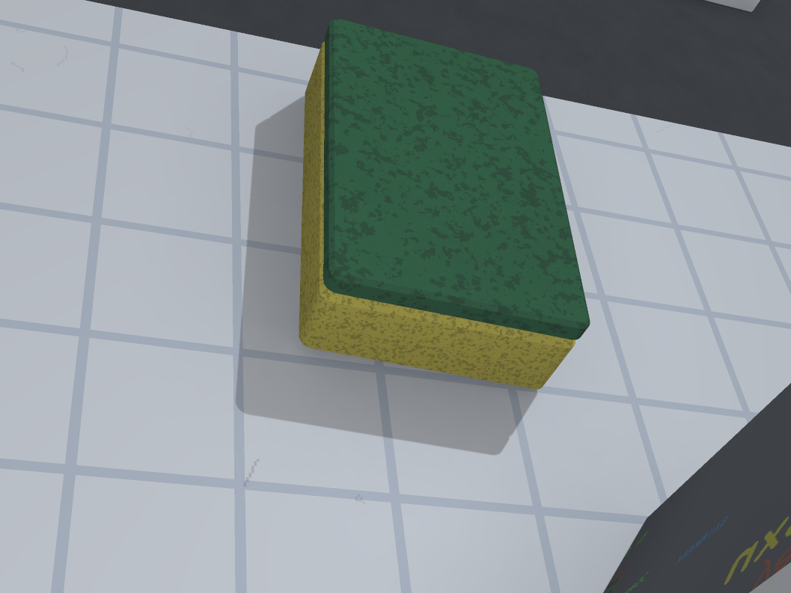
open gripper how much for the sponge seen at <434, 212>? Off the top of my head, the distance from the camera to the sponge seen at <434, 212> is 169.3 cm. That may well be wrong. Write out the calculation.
Depth ≈ 25.1 cm
Opposite edges: (303, 179), (570, 228)
Size in pixels = √((570 − 303)² + (228 − 179)²) = 271 px
Focal length ≈ 1050 px
Physical size = depth × size in pixels ÷ focal length = 25.1 × 271 ÷ 1050 = 6.5 cm
